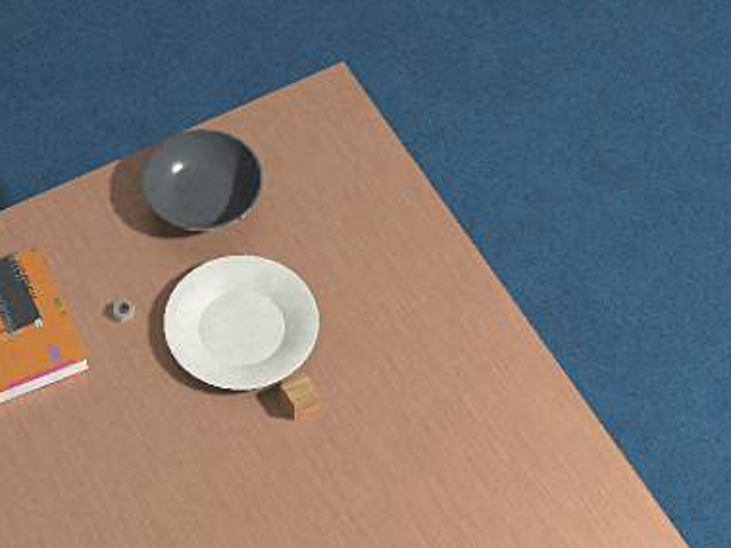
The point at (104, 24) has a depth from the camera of 2.94 m.
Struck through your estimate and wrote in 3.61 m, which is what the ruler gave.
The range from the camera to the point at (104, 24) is 3.61 m.
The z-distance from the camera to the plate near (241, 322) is 2.41 m.
